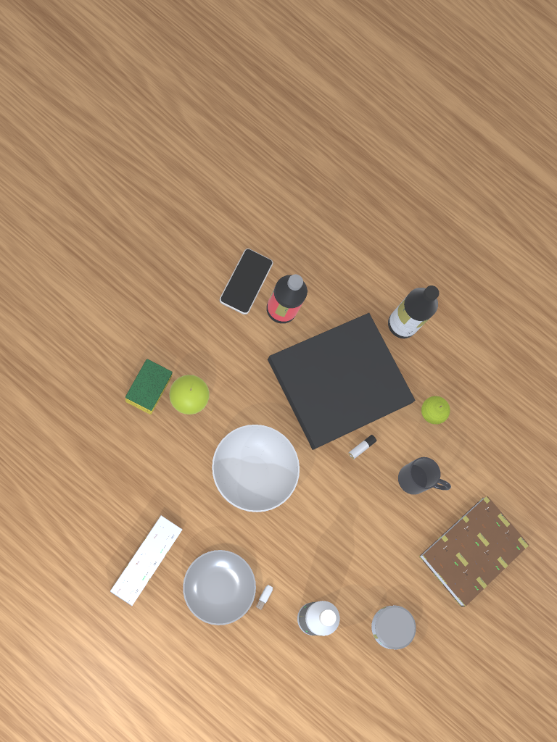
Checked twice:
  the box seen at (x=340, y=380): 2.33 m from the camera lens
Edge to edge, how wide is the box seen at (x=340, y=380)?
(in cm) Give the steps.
Distance from the camera = 233.0 cm (given)
Edge pixels: (289, 403), (391, 355)
Apparent span = sqrt((391 - 289)**2 + (403 - 355)**2) = 113 px
Focal length ~ 910 px
Actual span = distance from the camera * apparent span / focal length = 233.0 * 113 / 910 = 28.9 cm
